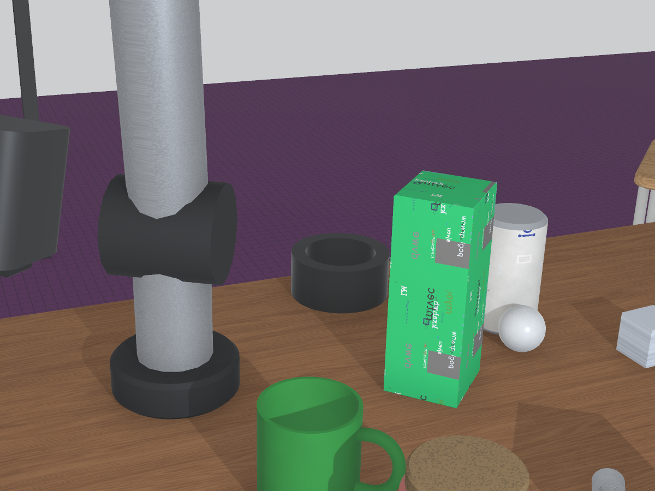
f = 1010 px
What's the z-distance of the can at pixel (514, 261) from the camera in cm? about 98.9 cm
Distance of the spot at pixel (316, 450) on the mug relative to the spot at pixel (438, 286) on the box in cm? about 21 cm
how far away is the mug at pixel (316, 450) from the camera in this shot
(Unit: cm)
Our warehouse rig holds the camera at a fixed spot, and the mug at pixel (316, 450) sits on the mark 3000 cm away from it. That 3000 cm doesn't fit this picture. I'd estimate 71.3 cm.
